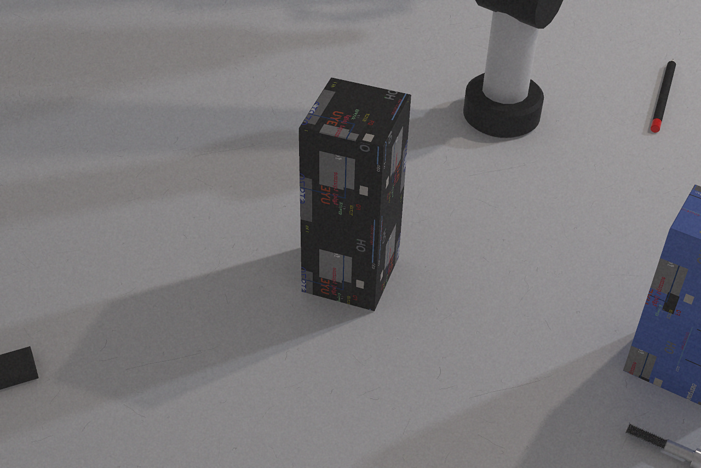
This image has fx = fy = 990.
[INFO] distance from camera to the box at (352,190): 798 mm.
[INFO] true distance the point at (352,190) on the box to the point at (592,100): 444 mm.
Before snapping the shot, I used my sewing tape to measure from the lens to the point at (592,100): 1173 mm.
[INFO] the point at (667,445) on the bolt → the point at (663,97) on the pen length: 500 mm.
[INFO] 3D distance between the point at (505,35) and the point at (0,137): 561 mm.
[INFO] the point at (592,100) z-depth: 1173 mm.
